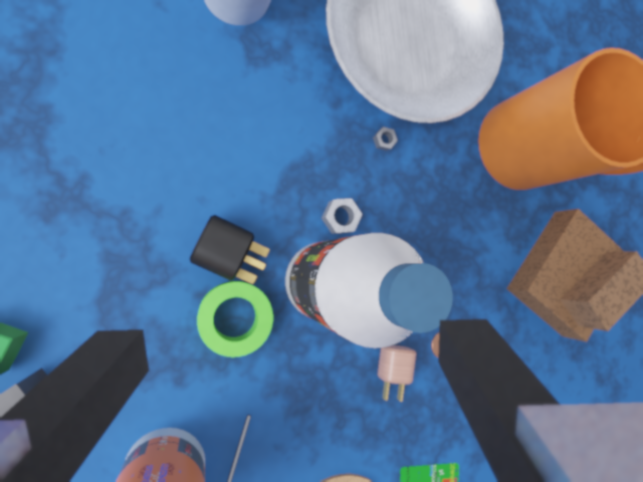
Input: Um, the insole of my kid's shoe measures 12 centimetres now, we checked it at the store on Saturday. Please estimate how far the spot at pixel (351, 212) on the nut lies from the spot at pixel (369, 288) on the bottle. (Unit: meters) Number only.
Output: 0.149
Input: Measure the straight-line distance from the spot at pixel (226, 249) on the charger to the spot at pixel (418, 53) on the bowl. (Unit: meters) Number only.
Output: 0.236
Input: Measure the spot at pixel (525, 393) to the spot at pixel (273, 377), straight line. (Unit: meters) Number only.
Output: 0.276
